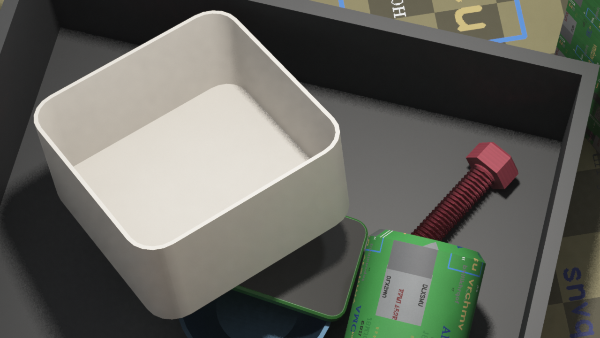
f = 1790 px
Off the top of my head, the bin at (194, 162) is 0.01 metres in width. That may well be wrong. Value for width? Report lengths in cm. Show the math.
Depth ≈ 117.0 cm
Endpoints: (83, 227), (307, 90)
Apparent size = √((307 − 83)² + (227 − 90)²) = 263 px
Real size = depth × apparent size ÷ focal length = 117.0 × 263 ÷ 1790 = 17.2 cm
